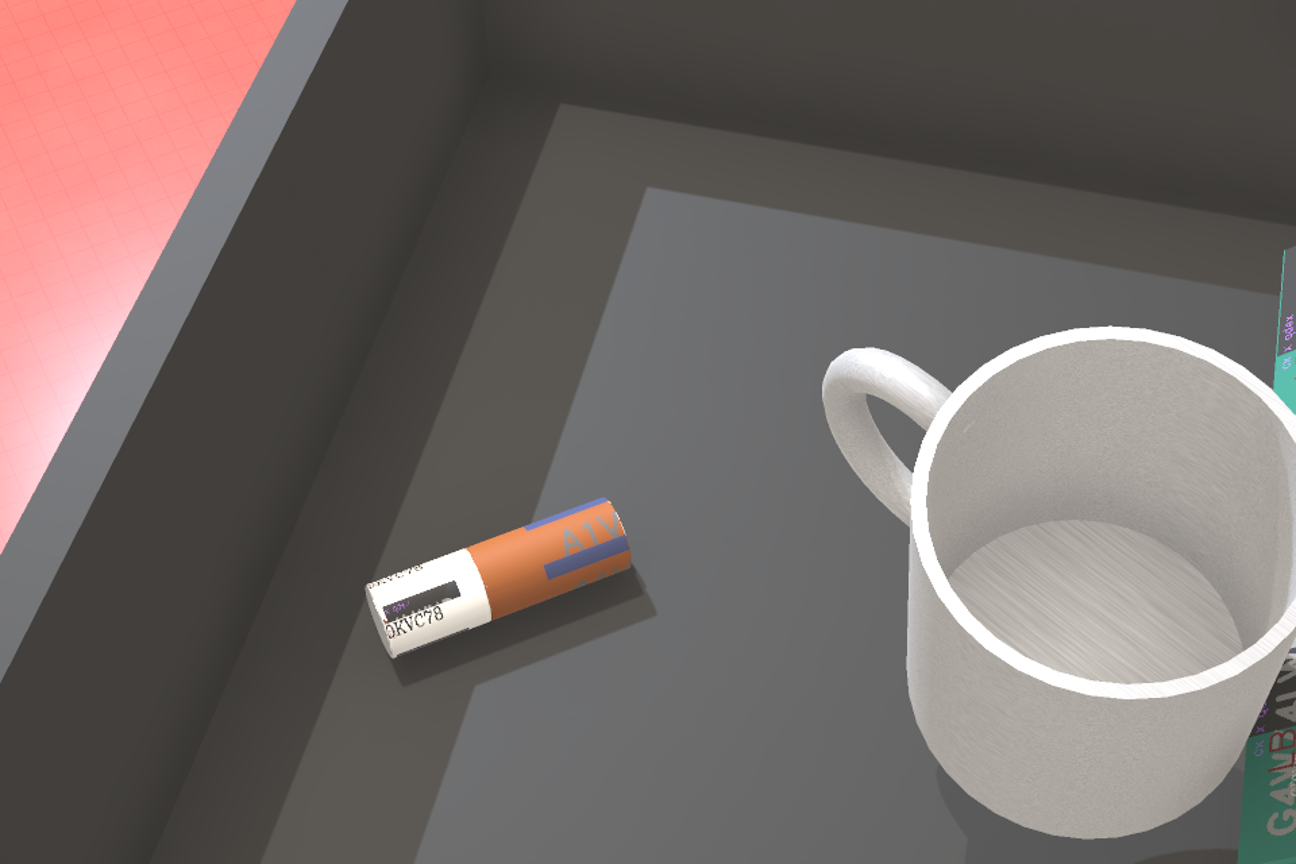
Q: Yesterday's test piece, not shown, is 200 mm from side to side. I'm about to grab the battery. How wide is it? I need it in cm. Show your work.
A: Distance ~ 54.6 cm
Opposite edges: (486, 541), (512, 612)
Size in the image = sqrt((512 - 486)**2 + (612 - 541)**2) = 76 px
Focal length ~ 2030 px
Real size = distance * size in the image / focal length = 54.6 * 76 / 2030 = 2.0 cm
